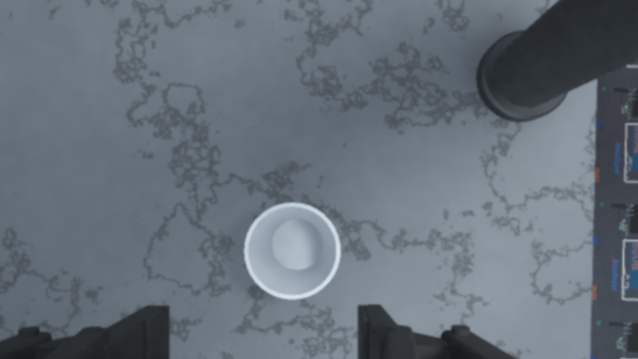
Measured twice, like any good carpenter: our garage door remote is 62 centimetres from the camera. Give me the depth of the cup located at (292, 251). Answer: 49.1 centimetres
